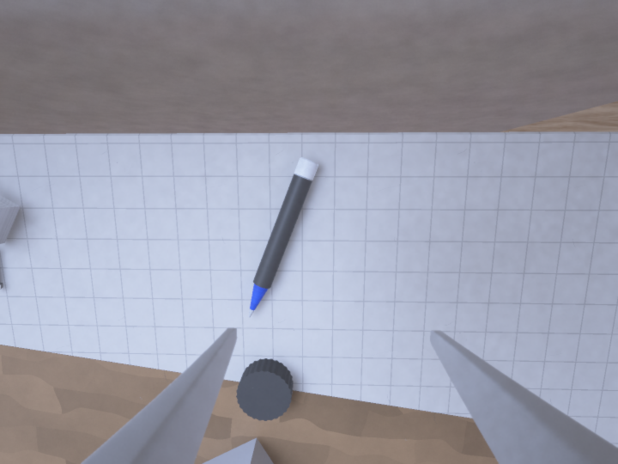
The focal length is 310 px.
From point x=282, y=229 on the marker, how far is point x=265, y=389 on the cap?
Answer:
Somewhere around 14.5 cm.
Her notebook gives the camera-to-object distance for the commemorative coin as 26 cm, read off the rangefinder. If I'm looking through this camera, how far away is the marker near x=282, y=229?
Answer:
Maybe 26.1 cm.
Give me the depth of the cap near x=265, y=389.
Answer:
Maybe 28.2 cm.
